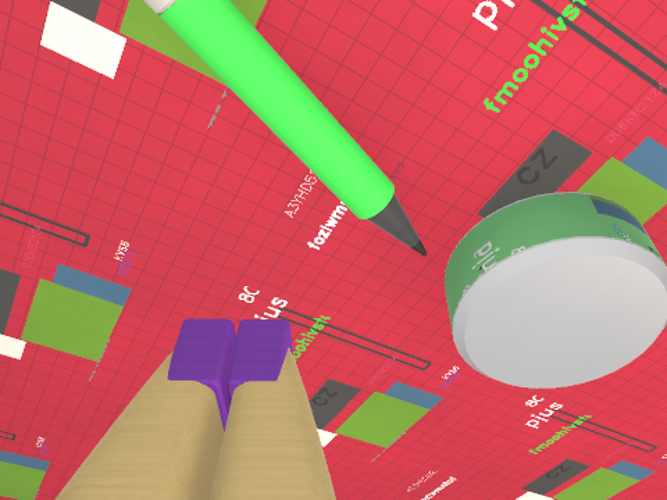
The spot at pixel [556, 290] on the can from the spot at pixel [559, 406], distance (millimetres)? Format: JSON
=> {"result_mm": 136}
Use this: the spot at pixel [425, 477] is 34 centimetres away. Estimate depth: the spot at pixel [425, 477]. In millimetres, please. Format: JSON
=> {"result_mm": 340}
